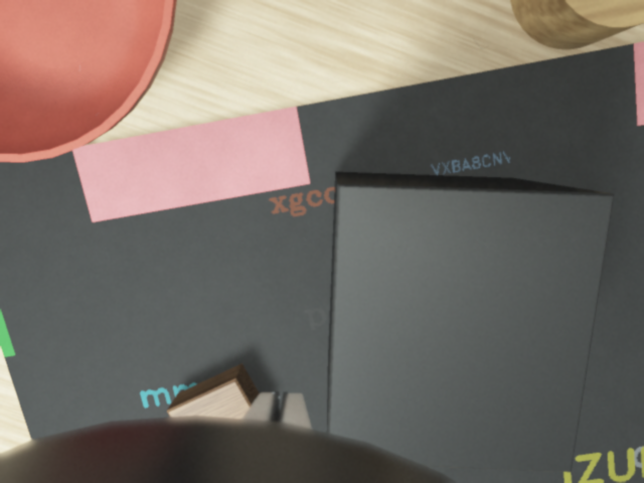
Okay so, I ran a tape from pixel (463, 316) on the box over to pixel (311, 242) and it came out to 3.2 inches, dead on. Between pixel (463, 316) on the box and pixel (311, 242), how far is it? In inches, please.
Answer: 3.2 inches.
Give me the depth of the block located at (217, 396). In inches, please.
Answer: About 7.4 inches.
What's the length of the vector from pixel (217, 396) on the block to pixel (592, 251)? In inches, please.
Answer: About 5.7 inches.
